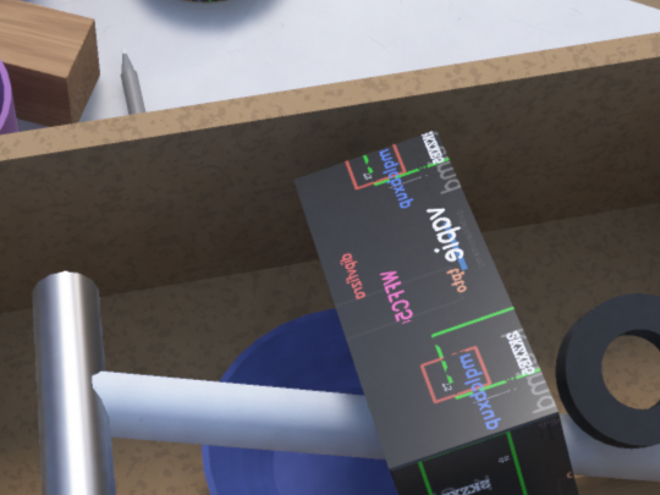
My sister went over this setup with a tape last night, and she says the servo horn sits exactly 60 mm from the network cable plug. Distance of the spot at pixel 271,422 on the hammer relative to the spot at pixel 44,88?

The 3D distance between the spot at pixel 271,422 on the hammer and the spot at pixel 44,88 comes to 270 mm.

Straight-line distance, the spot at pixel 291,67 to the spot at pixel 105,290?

A straight line from the spot at pixel 291,67 to the spot at pixel 105,290 would be 168 mm long.

